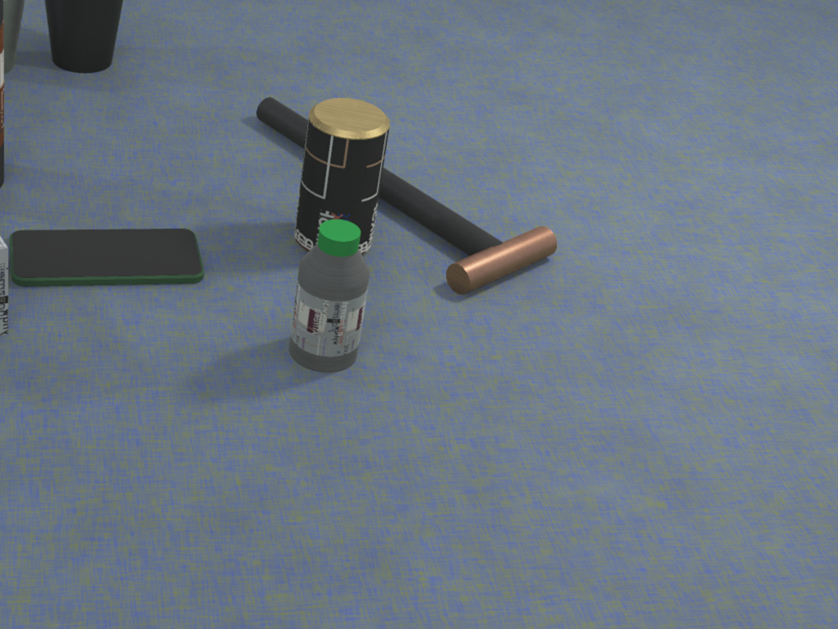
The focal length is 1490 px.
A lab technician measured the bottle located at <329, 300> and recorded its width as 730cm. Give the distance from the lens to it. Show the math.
730cm can't be right, so I'll go by the picture.
Actual span: about 5.0 cm
Endpoints: (296, 291), (364, 300)
Span in the image = sqrt((364 - 296)^2 + (300 - 291)^2) = 69 px
Depth = focal length * actual span / span in the image = 1490 * 5.0 / 69 = 108.0 cm
